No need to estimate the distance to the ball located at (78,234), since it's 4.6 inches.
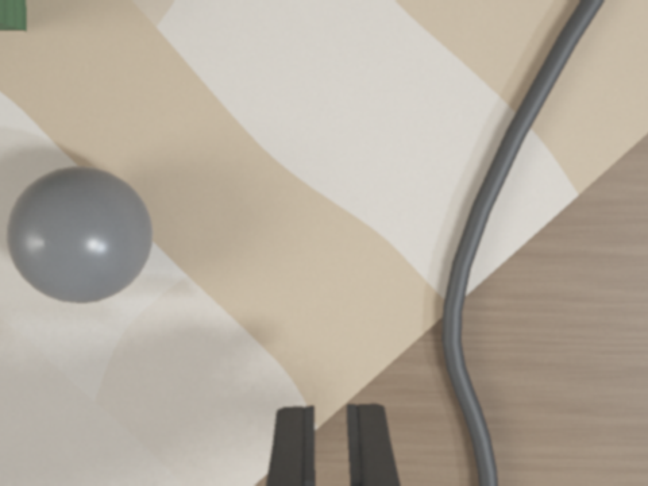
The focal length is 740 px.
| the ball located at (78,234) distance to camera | 4.6 inches |
